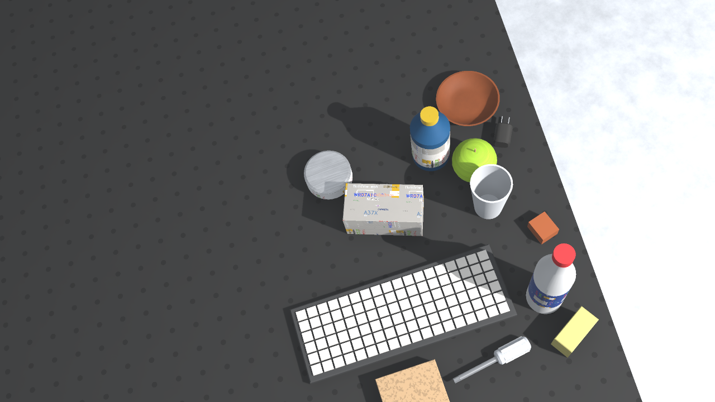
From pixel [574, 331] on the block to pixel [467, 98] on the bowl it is 474 mm.
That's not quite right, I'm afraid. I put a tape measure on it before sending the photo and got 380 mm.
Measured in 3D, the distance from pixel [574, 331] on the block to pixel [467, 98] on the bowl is 380 mm.
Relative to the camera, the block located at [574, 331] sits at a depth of 954 mm.
